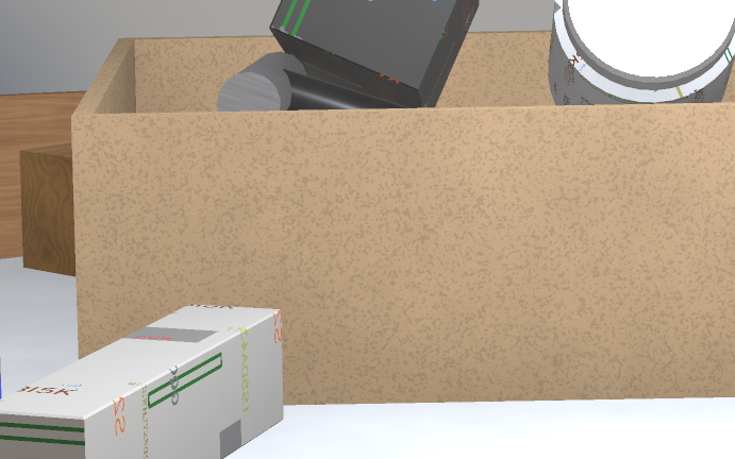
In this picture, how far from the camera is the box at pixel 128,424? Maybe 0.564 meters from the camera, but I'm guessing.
0.982 meters
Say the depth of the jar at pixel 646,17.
1.242 meters
